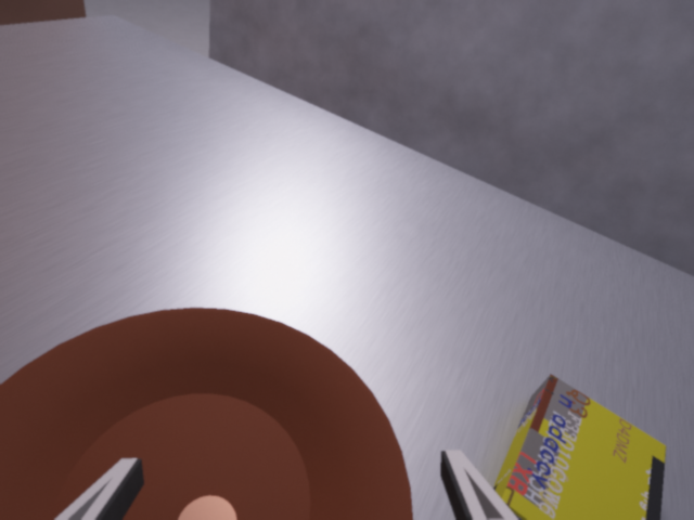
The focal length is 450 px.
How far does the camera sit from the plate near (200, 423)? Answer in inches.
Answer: 6.8 inches
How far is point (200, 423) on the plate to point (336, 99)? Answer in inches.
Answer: 21 inches
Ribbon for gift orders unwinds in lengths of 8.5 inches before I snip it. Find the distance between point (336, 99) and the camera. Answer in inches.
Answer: 24.4 inches
